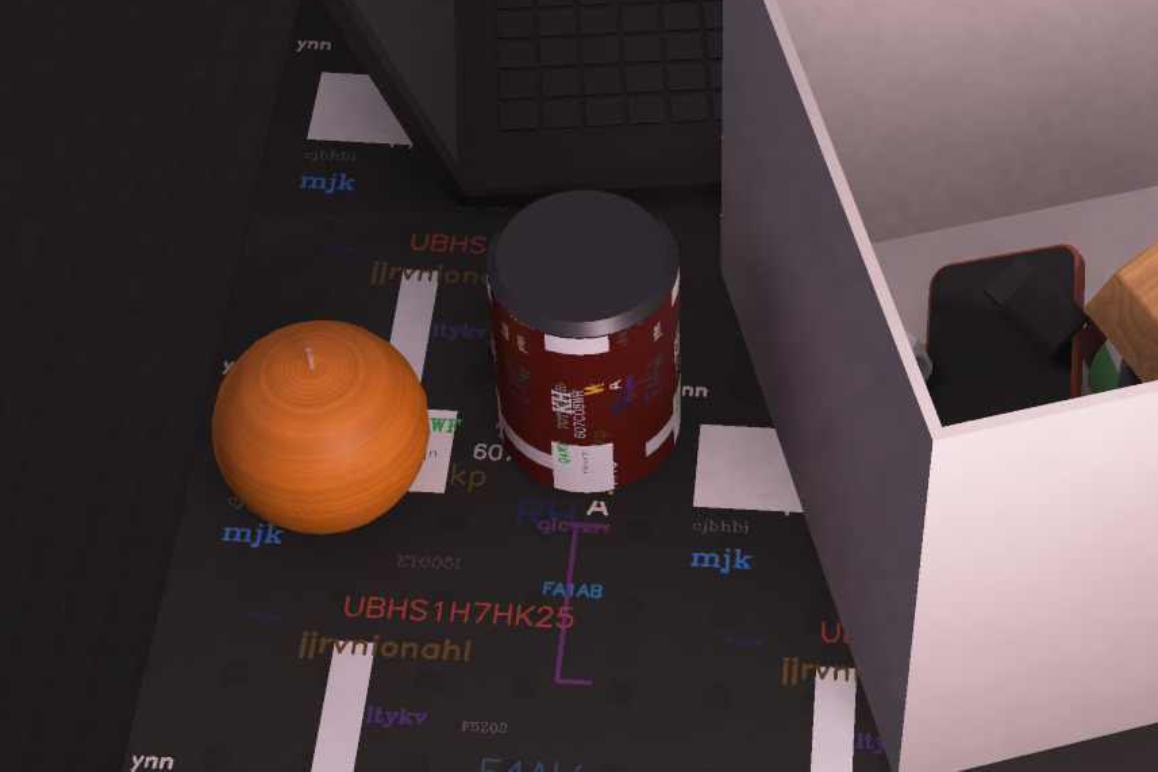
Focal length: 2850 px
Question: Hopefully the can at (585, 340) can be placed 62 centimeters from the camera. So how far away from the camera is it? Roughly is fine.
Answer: approximately 108 centimeters

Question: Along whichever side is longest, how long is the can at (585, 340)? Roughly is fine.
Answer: approximately 13 centimeters

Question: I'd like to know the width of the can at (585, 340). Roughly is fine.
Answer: approximately 7 centimeters

